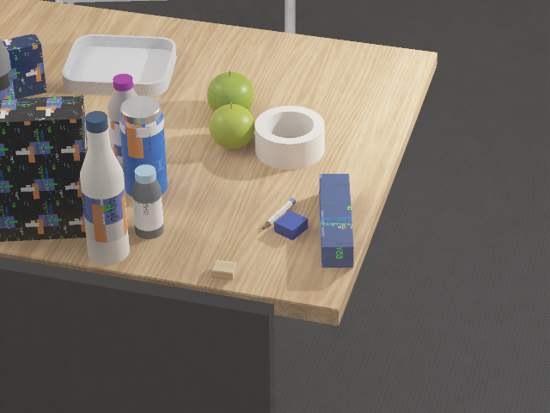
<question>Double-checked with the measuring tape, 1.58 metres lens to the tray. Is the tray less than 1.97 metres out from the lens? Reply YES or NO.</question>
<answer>YES</answer>
